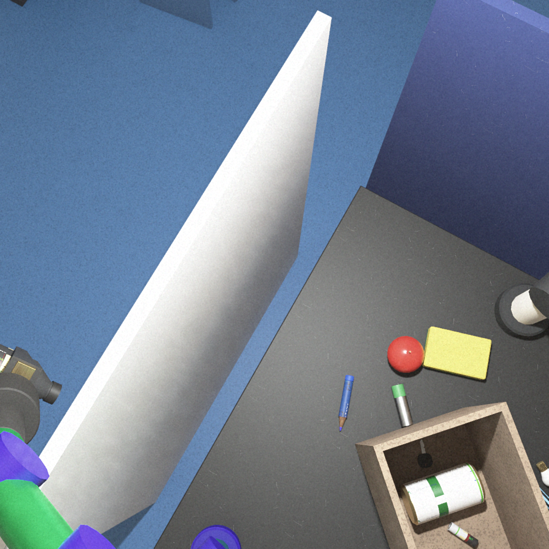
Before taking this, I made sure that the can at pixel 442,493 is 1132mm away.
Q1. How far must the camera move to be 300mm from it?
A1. 832mm

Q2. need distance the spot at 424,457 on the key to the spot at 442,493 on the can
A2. 86mm

